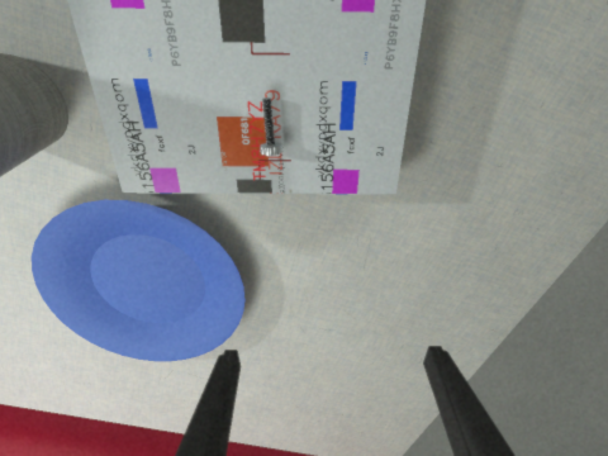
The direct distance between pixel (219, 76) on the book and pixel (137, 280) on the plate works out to 0.216 meters.
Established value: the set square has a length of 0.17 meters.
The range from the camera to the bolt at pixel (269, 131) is 0.21 meters.
